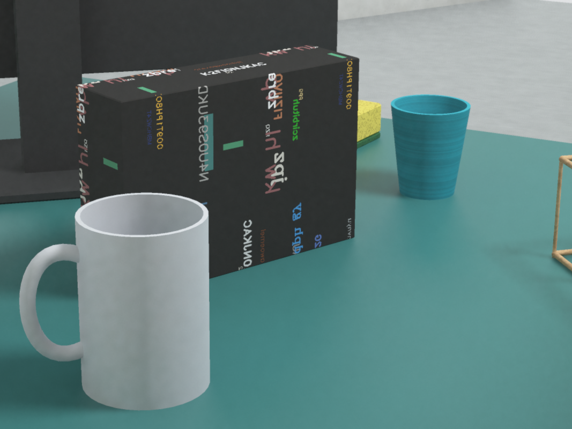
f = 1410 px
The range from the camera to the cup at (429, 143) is 1.218 m.
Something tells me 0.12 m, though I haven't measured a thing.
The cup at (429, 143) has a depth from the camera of 1.218 m.
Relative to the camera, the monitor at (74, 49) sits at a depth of 1.246 m.
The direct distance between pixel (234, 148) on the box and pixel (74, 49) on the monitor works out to 0.269 m.
